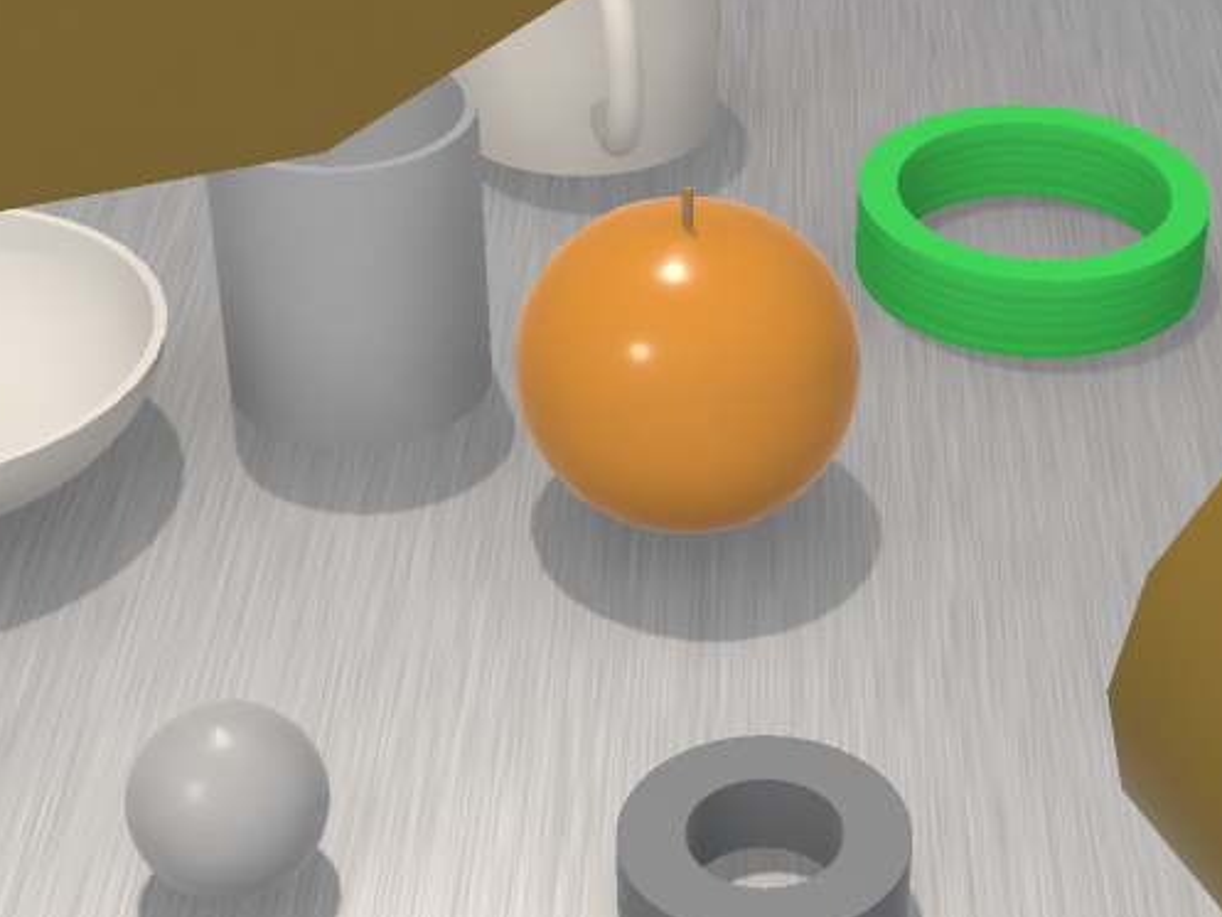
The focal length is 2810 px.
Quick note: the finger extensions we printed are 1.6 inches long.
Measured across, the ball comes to 1.5 inches.
